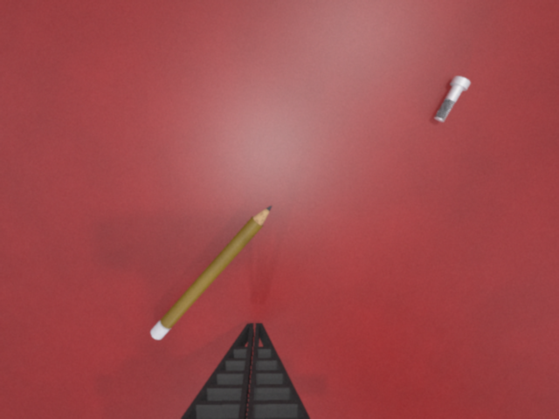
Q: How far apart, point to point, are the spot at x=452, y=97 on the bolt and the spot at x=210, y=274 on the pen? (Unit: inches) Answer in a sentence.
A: In the real scene, the spot at x=452, y=97 on the bolt and the spot at x=210, y=274 on the pen are separated by 5.7 inches, point to point.
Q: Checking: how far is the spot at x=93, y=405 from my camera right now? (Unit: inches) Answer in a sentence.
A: The z-distance from the camera to the spot at x=93, y=405 is 8 inches.
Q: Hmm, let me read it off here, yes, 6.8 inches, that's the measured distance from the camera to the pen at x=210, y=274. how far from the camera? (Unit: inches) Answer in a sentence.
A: The distance from the camera to the pen at x=210, y=274 is 6.8 inches.
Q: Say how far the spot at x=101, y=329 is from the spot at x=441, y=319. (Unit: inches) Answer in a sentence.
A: Measured point to point, the spot at x=101, y=329 and the spot at x=441, y=319 are 7.5 inches apart.
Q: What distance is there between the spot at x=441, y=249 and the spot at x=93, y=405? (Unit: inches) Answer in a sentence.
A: The 3D distance between the spot at x=441, y=249 and the spot at x=93, y=405 comes to 8.8 inches.
